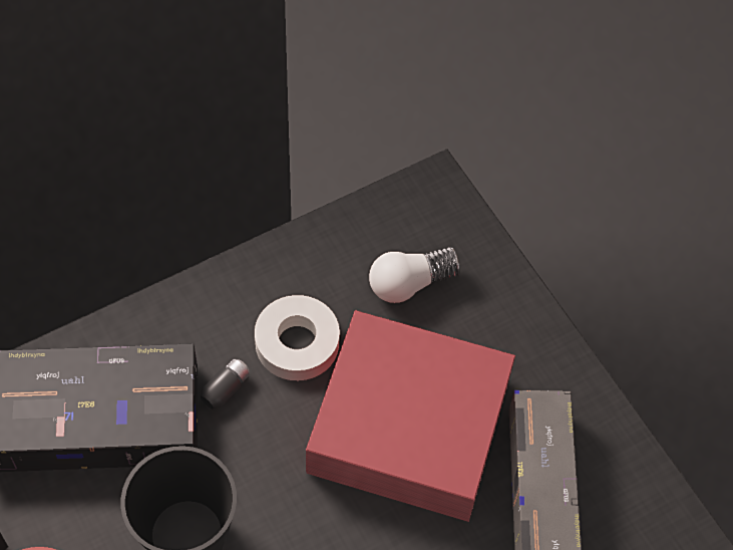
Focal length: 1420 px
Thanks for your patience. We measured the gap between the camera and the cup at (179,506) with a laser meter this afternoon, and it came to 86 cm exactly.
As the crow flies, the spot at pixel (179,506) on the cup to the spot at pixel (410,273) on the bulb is 21 cm.
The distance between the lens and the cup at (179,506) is 86 cm.
